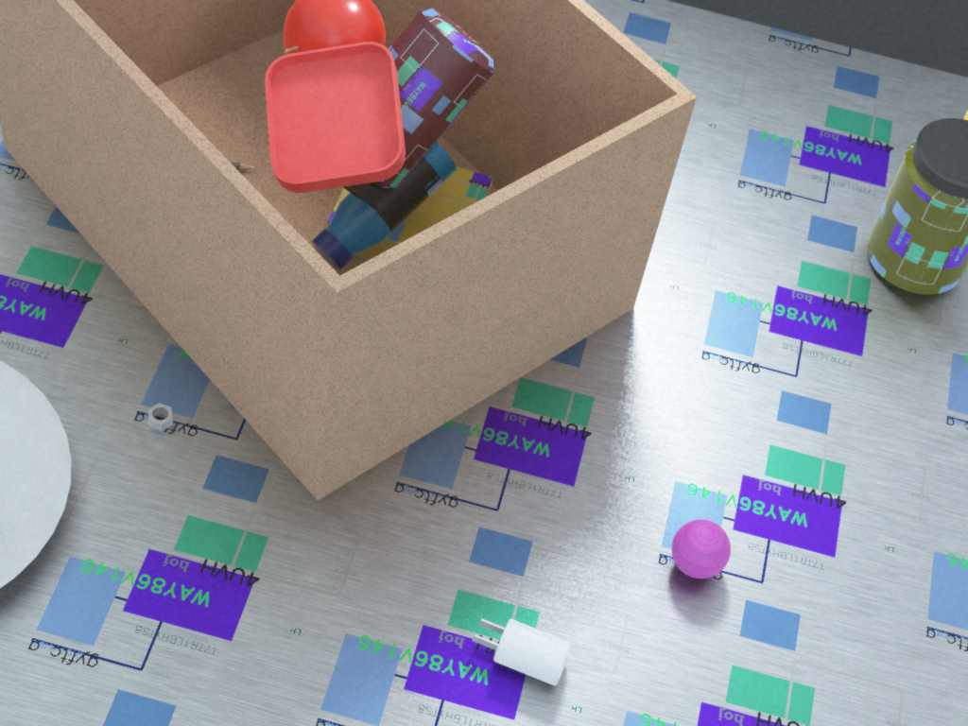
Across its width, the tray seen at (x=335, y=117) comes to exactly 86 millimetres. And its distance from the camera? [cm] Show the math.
Real span: about 8.6 cm (from the question)
Edges: (269, 127), (400, 107)
Span in the image = sqrt((400 - 269)^2 + (127 - 107)^2) = 133 px
Focal length: about 1790 px
Distance from the camera = focal length * real span / span in the image = 1790 * 8.6 / 133 = 115.7 cm
